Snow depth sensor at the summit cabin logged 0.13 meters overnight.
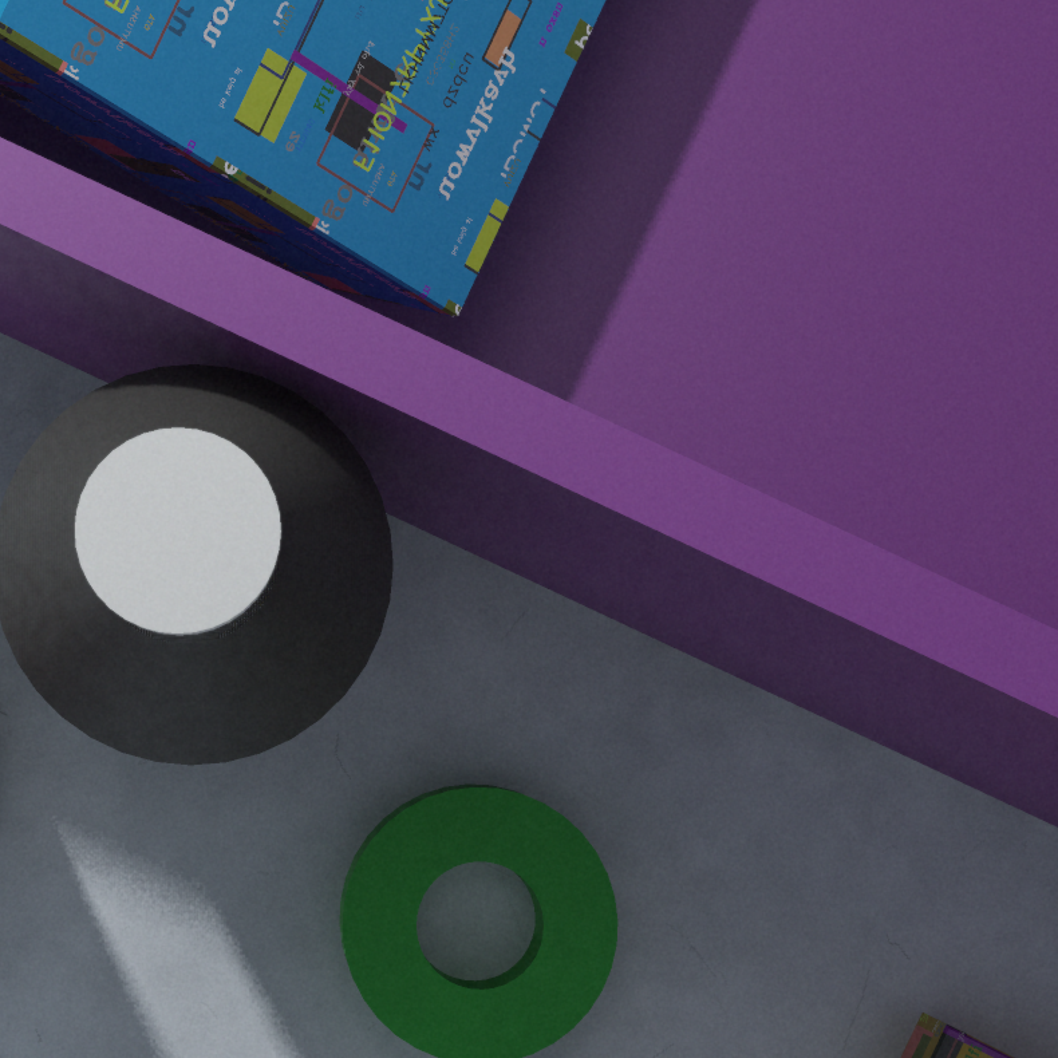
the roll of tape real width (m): 0.068
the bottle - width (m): 0.075
